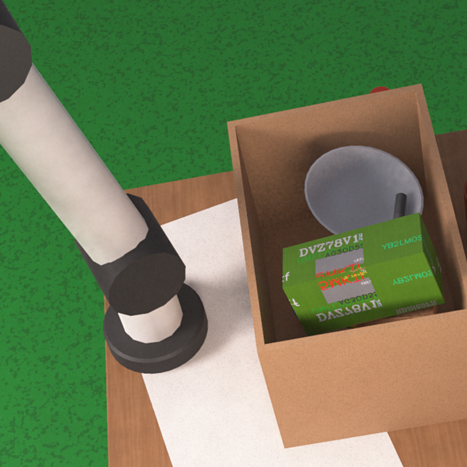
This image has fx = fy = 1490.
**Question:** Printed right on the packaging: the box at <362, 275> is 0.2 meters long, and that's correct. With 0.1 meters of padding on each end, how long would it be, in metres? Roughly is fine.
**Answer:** 0.4 meters

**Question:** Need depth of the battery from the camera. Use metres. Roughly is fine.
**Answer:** about 2.1 meters

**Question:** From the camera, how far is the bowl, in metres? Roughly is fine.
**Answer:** about 2.1 meters

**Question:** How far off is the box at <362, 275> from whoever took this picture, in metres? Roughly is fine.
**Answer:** about 1.9 meters

